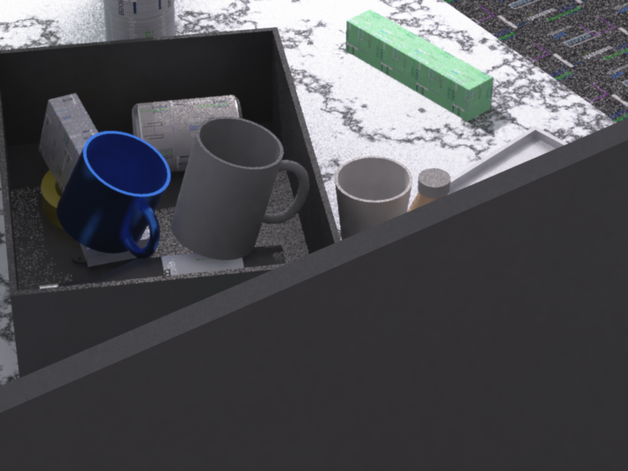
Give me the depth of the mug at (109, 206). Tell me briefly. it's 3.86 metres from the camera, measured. 3.86 metres from the camera.
